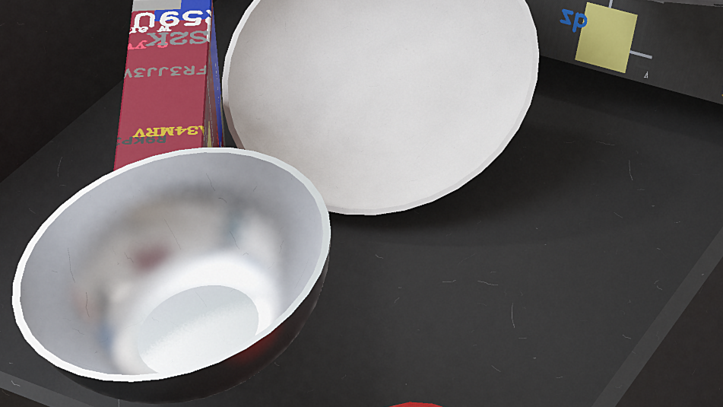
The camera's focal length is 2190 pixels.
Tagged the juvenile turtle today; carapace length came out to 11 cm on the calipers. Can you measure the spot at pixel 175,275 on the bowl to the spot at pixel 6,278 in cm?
14.7 cm.
